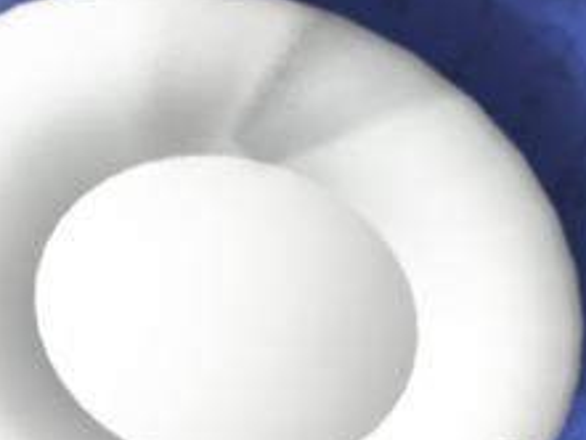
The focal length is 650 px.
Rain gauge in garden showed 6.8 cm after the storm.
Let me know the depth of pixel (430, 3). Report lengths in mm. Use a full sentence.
Along the camera's viewing axis, pixel (430, 3) is 133 mm out.
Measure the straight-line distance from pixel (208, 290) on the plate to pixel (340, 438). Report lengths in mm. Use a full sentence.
A string stretched from pixel (208, 290) on the plate to pixel (340, 438) would measure 57 mm.
